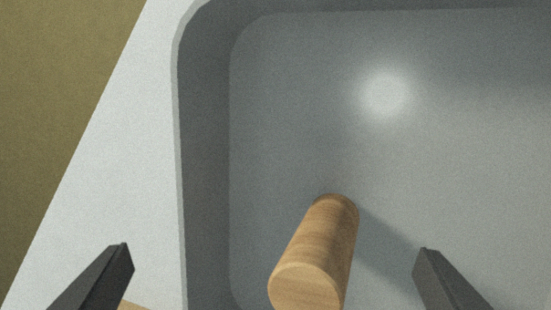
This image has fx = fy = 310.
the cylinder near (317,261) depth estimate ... 0.11 m
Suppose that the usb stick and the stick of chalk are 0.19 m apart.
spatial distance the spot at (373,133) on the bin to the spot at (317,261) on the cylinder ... 0.08 m
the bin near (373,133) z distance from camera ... 0.16 m
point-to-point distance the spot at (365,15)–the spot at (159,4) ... 0.12 m
